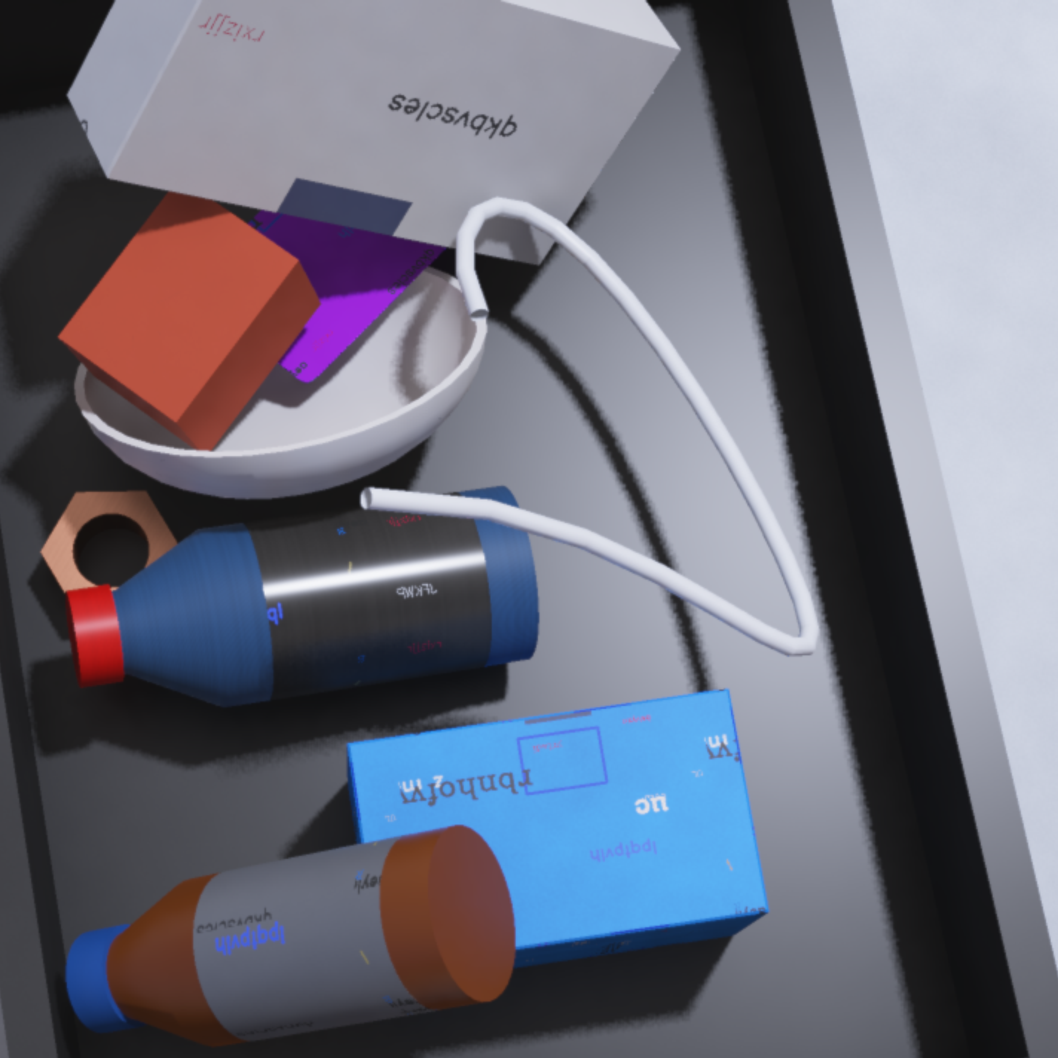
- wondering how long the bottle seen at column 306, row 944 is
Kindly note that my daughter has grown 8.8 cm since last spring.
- 13.3 cm
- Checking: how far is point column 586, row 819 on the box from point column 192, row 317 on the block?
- 18.8 cm
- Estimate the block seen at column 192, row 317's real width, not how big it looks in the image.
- 6 cm
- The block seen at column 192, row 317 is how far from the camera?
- 79.3 cm
